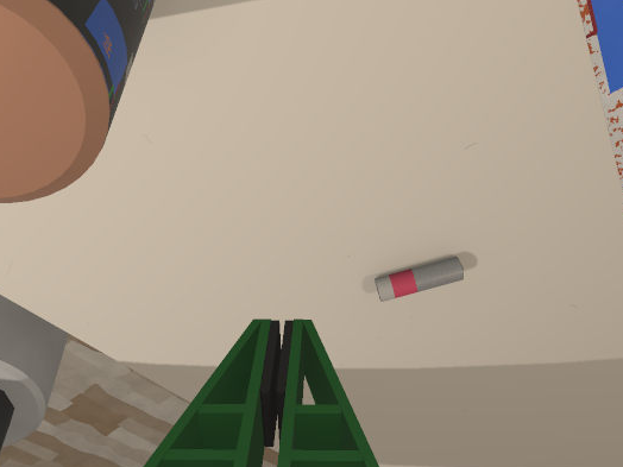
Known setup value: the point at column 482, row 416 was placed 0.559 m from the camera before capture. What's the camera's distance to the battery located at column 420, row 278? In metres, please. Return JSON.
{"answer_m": 0.417}
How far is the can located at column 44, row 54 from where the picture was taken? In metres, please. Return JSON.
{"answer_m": 0.142}
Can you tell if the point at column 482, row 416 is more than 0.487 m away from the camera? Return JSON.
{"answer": true}
